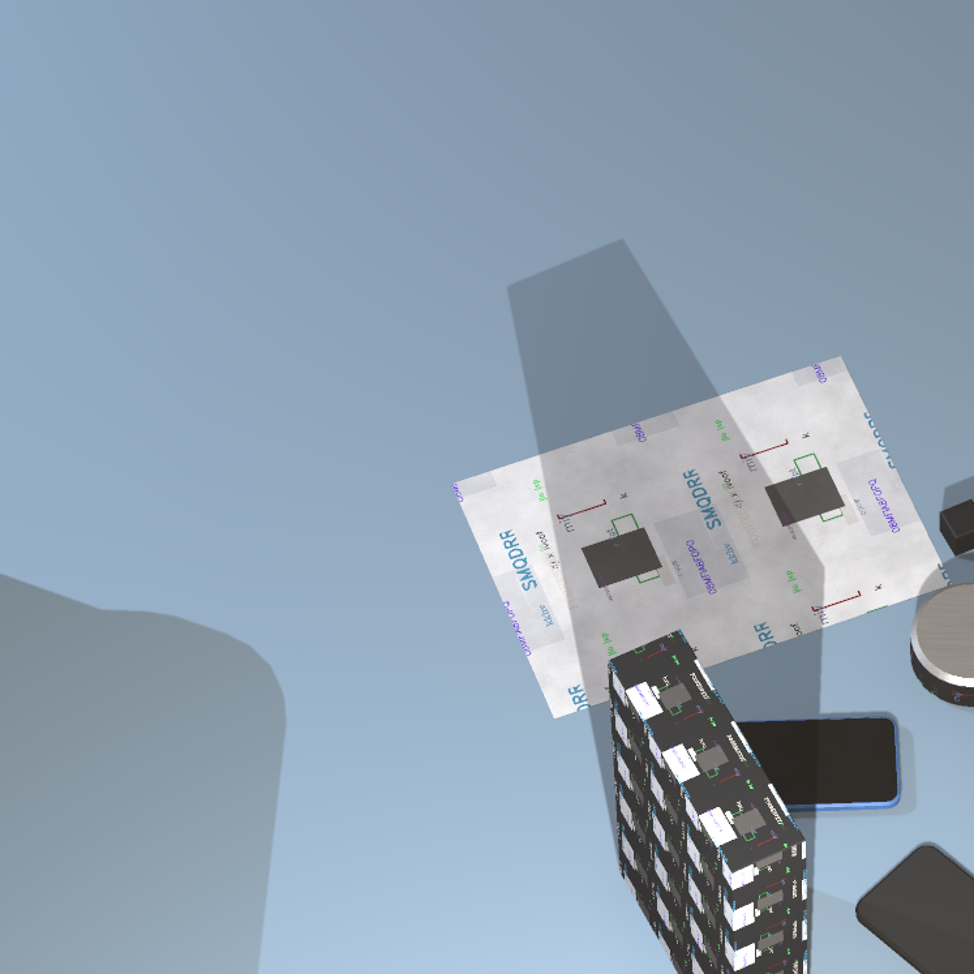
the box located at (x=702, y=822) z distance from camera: 3.87 m
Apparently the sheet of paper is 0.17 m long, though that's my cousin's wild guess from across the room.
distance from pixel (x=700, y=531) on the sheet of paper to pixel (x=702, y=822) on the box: 0.48 m
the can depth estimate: 4.22 m
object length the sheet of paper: 0.3 m
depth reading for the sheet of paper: 4.32 m
